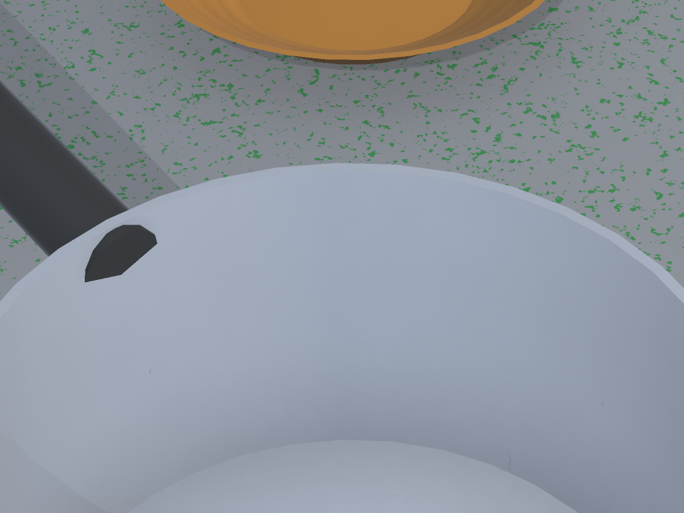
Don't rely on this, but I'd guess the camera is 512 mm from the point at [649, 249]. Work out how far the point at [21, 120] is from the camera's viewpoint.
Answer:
451 mm
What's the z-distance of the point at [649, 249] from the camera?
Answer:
568 mm
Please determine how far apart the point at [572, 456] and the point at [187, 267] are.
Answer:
111 mm
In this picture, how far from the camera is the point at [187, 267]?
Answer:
450 mm
